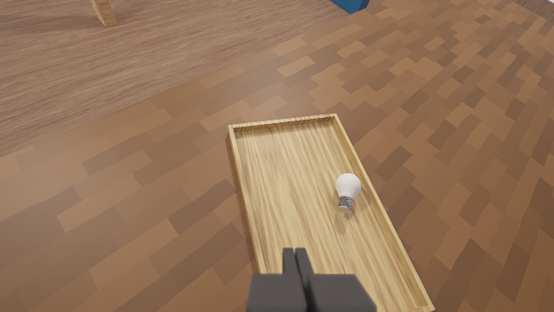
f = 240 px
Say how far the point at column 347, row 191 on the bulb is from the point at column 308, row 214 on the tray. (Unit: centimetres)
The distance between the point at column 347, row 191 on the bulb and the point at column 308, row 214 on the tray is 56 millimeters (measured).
5.6 centimetres.
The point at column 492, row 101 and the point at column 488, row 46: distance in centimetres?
23.9 centimetres.
